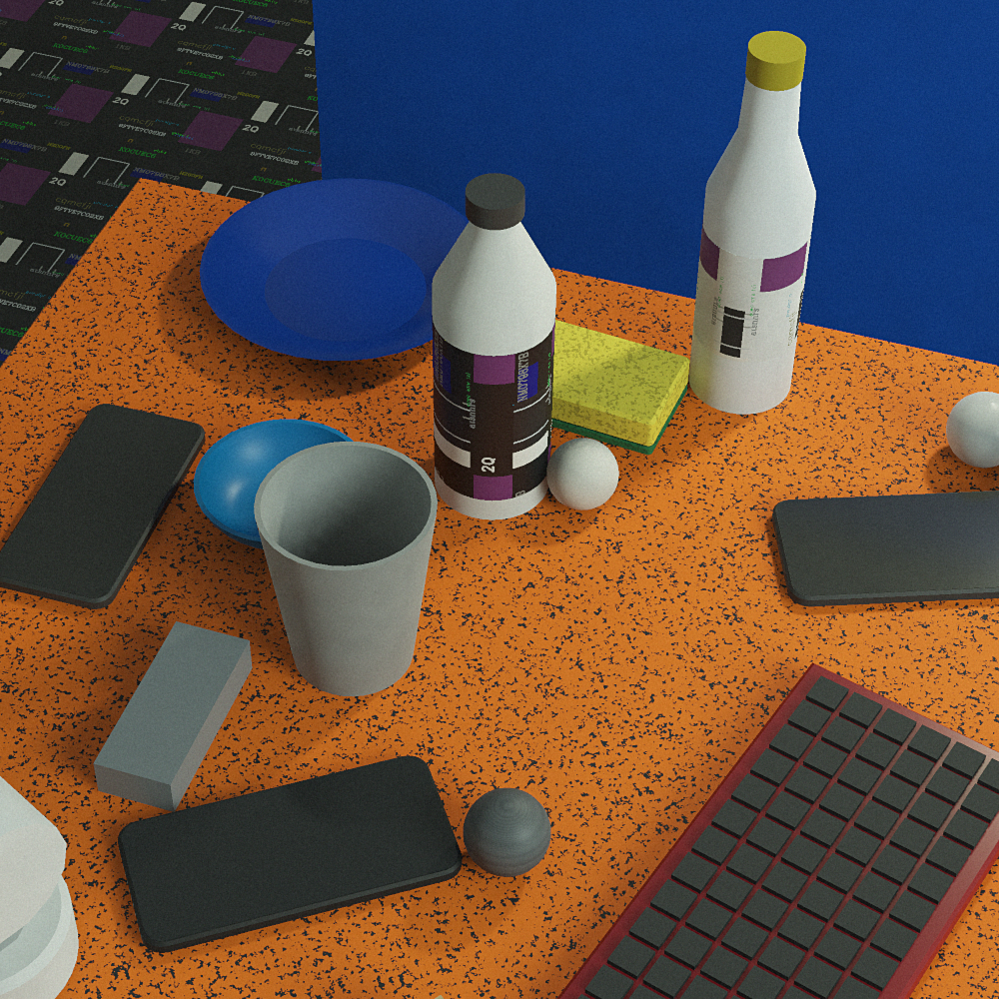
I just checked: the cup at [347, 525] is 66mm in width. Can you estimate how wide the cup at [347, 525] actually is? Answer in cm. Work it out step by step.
True size = 6.6 cm (your figure)
So the width is 6.6 cm.
